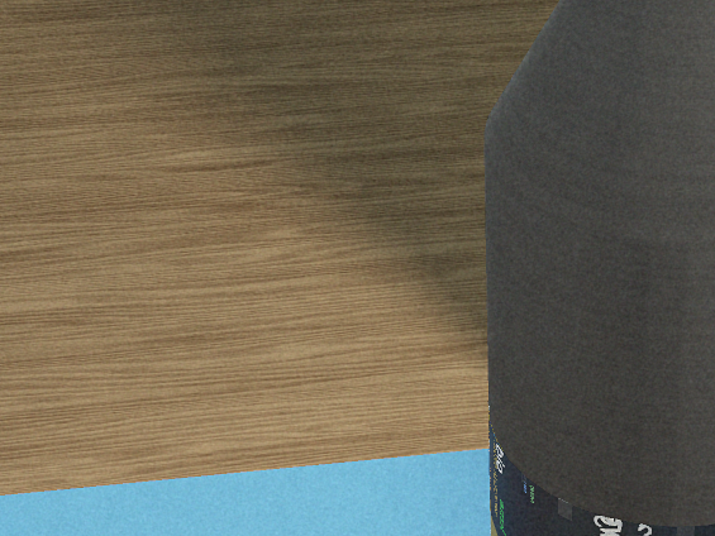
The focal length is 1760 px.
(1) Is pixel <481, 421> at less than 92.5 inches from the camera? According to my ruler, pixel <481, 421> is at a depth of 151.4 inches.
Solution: no
